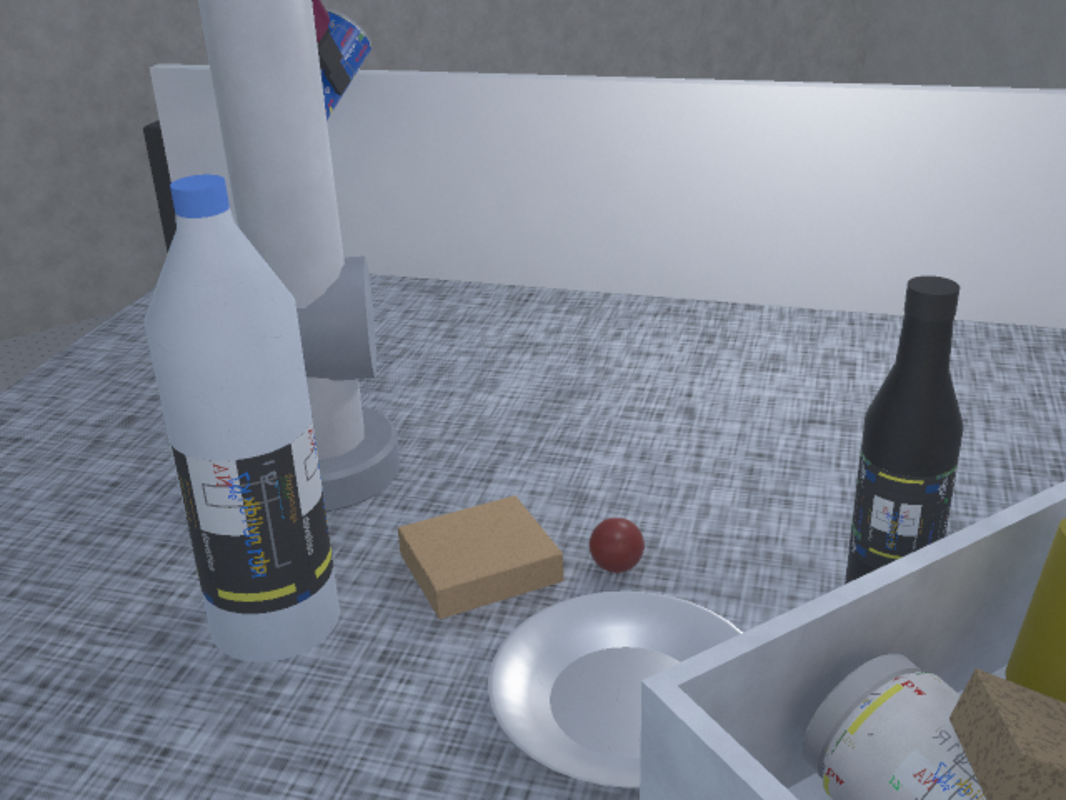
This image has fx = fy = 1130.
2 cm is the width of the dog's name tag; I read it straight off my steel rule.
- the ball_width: 3.8 cm
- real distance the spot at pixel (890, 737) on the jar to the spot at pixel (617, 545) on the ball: 28.4 cm
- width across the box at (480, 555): 9.9 cm
